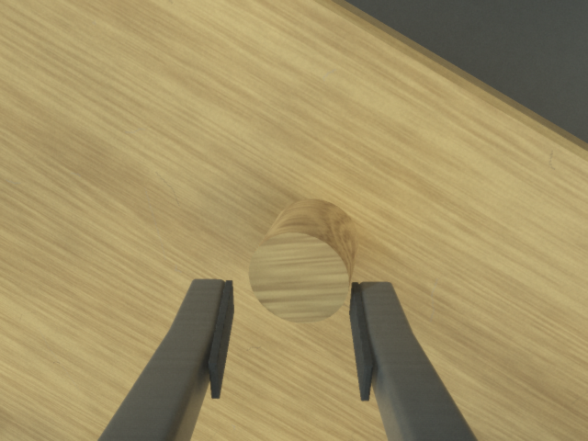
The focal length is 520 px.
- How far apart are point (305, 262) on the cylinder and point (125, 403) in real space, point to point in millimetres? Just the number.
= 54
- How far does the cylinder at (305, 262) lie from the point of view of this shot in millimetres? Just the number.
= 134
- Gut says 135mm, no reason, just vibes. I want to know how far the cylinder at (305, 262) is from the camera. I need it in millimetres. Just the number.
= 134
